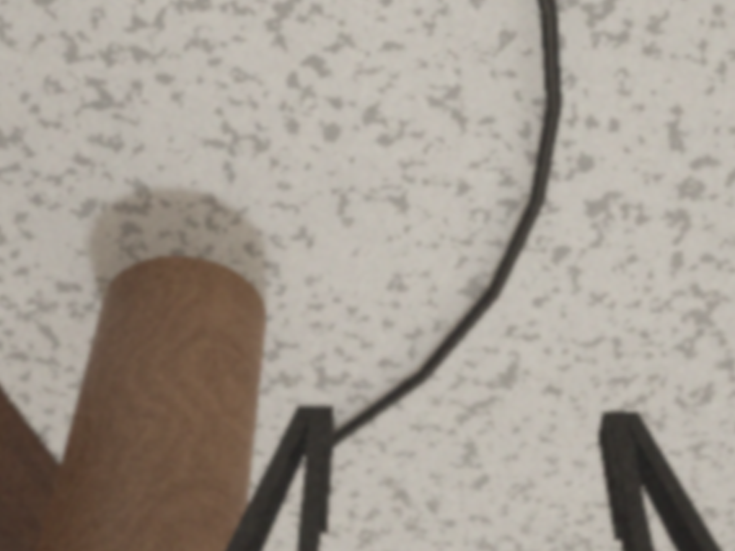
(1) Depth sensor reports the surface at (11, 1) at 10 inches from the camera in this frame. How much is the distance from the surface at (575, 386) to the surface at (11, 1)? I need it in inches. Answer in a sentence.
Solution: The distance from the surface at (575, 386) to the surface at (11, 1) is 8 inches.
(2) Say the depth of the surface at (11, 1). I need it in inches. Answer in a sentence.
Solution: Relative to the camera, the surface at (11, 1) sits at a depth of 10 inches.
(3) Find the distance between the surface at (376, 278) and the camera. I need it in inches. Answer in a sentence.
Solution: Seen from the camera, the surface at (376, 278) lies at a depth of 13 inches.
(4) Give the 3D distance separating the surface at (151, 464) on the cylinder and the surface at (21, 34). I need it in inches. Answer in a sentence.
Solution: The Euclidean distance from the surface at (151, 464) on the cylinder to the surface at (21, 34) measures 4 inches.
